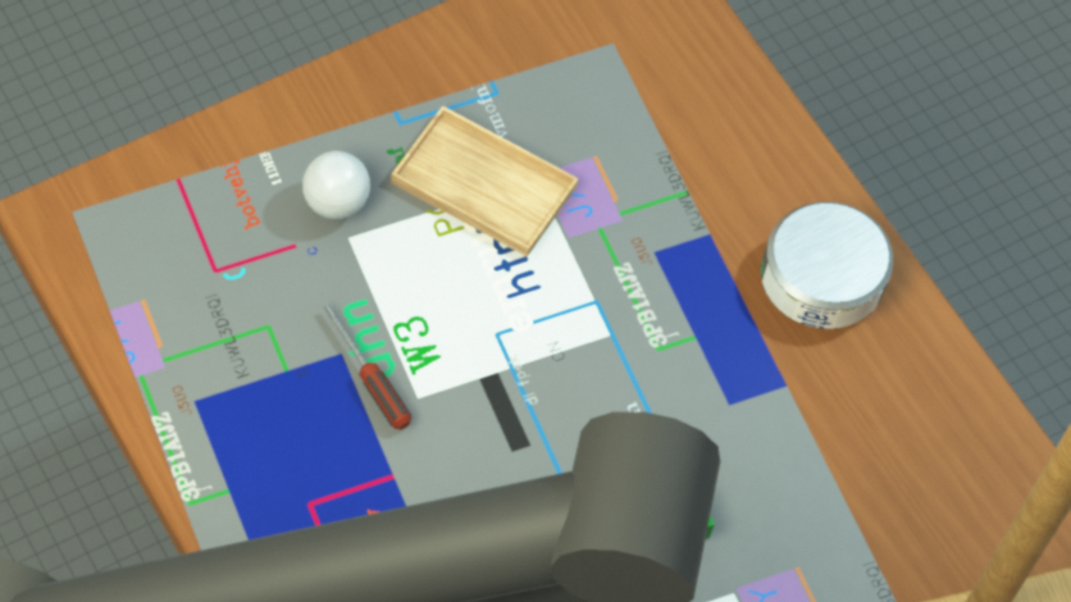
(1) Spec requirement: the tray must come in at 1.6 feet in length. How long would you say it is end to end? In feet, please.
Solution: 0.4 feet, roughly.
